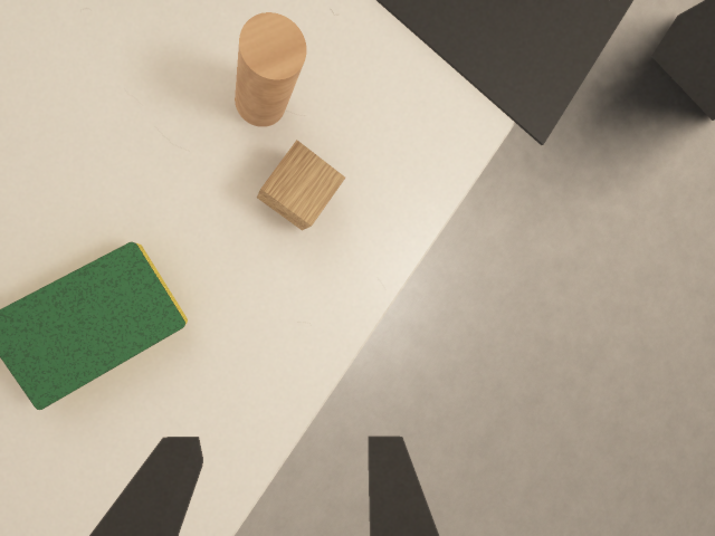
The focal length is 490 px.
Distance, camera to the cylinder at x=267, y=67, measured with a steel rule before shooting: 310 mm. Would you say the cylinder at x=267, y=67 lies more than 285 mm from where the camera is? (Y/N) Y.
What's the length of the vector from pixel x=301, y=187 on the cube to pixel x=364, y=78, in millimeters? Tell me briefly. Pixel x=301, y=187 on the cube and pixel x=364, y=78 are 135 mm apart.
